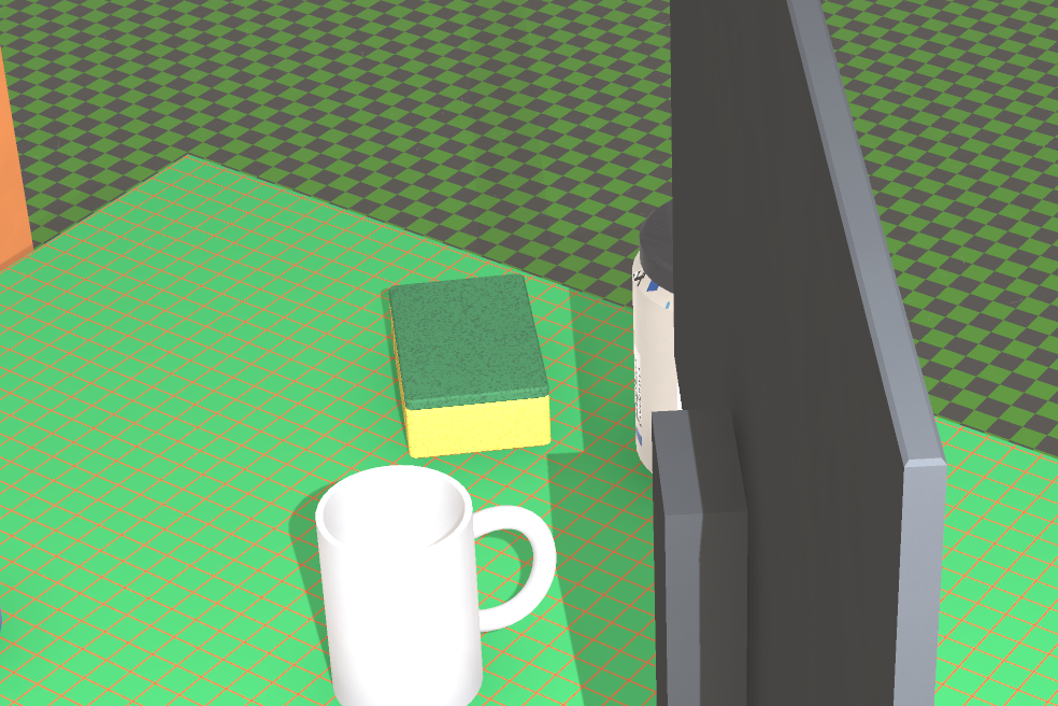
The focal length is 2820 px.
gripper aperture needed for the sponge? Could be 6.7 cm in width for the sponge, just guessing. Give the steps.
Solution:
Depth ~ 135.8 cm
Edges: (397, 373), (541, 358)
Apparent span = sqrt((541 - 397)**2 + (373 - 358)**2) = 145 px
Real span = depth * apparent span / focal length = 135.8 * 145 / 2820 = 7.0 cm
